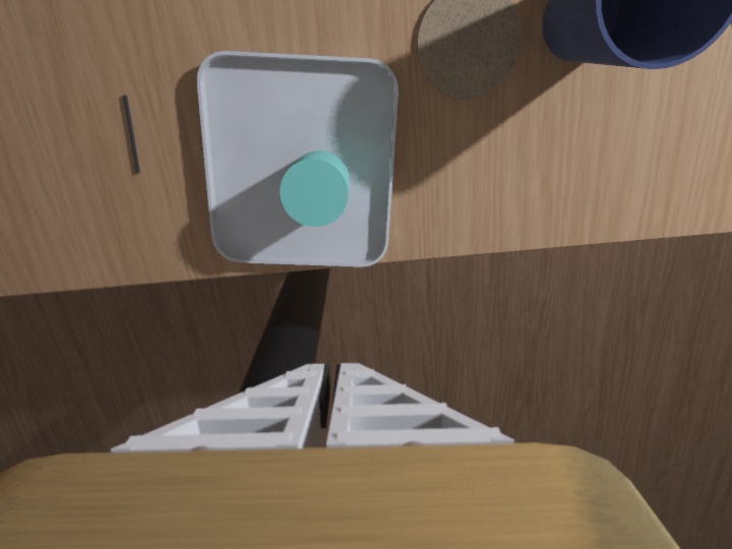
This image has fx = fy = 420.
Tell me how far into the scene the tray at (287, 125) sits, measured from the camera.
~0.37 m

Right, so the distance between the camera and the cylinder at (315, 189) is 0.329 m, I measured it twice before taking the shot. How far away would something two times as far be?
0.658 m

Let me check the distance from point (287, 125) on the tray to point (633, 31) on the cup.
~0.283 m

